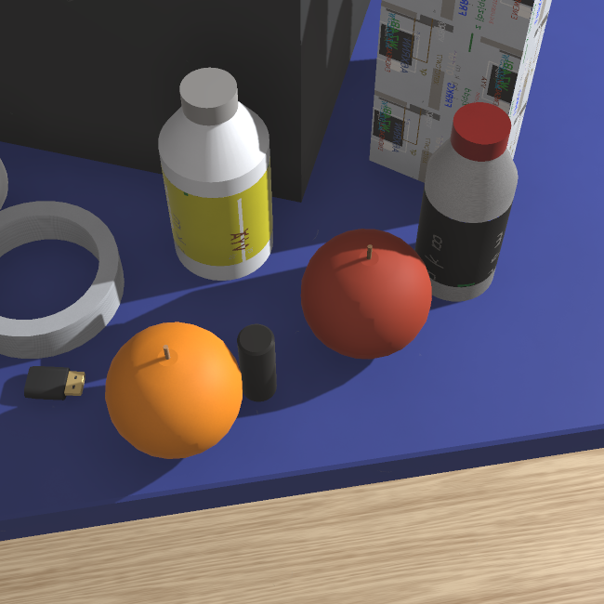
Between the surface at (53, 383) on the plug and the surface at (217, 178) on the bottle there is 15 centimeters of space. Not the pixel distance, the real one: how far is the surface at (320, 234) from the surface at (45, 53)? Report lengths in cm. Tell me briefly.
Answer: Straight line: 20 centimeters.
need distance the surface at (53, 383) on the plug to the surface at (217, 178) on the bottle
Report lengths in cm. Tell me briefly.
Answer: From what you told me, 15 centimeters.
